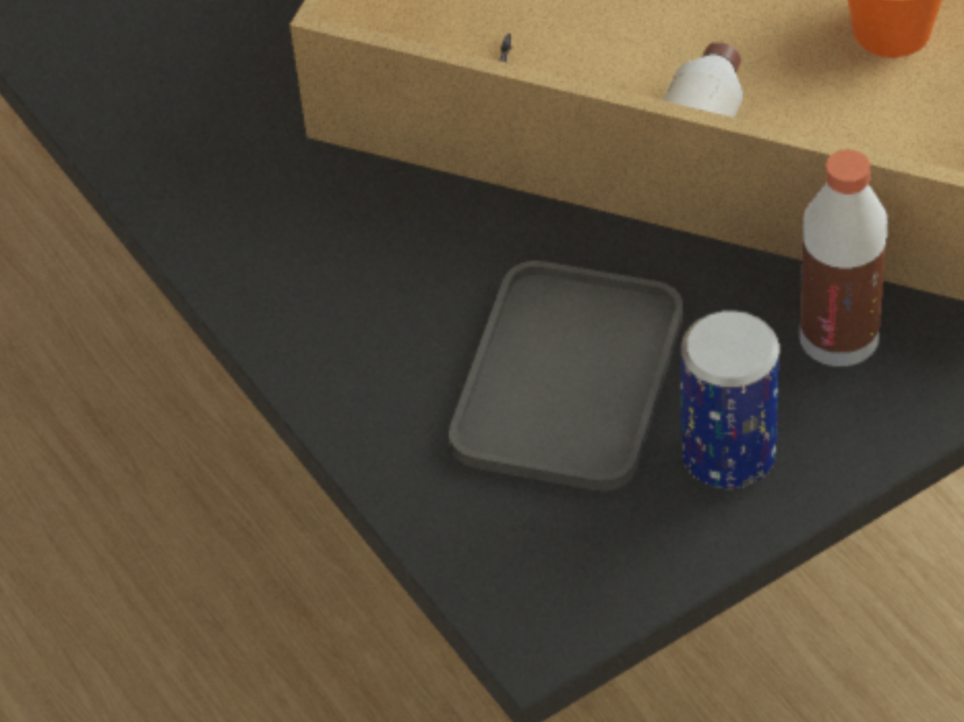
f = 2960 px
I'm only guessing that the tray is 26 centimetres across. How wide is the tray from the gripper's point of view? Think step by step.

Distance ≈ 213.7 cm
Edges: (479, 347), (656, 402)
Apparent span = √((656 − 479)² + (402 − 347)²) = 185 px
True span = distance × apparent span / focal length = 213.7 × 185 / 2960 = 13.4 cm
